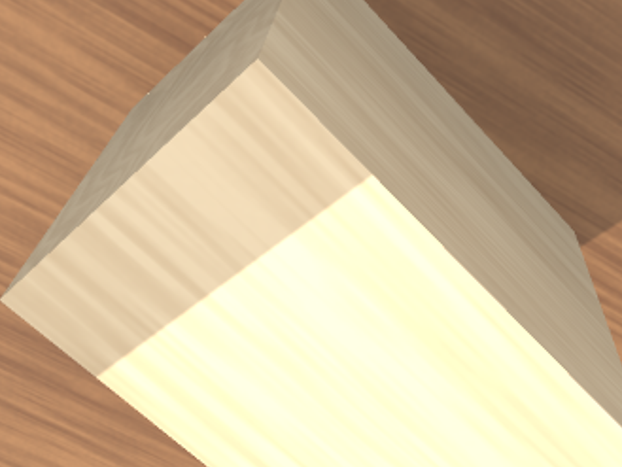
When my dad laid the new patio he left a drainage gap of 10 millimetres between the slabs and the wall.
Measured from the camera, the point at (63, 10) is 113 millimetres away.
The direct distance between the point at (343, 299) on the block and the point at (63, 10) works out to 55 millimetres.
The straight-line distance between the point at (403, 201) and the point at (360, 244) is 5 millimetres.
